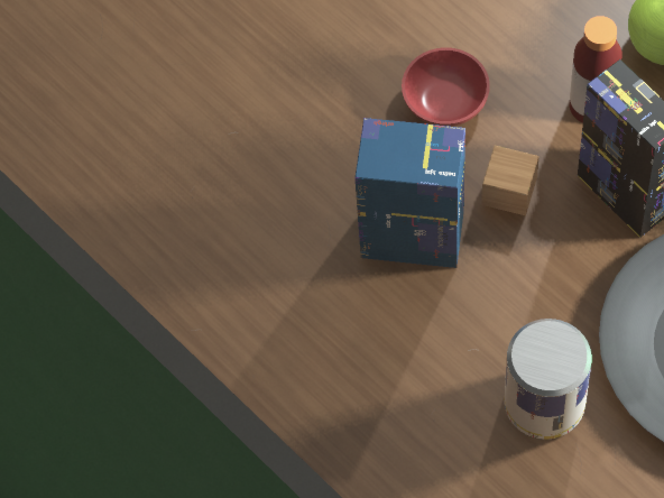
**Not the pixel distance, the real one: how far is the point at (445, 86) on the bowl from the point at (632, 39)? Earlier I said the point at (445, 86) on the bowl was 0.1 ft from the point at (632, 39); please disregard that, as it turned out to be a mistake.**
They're about 0.6 ft apart.

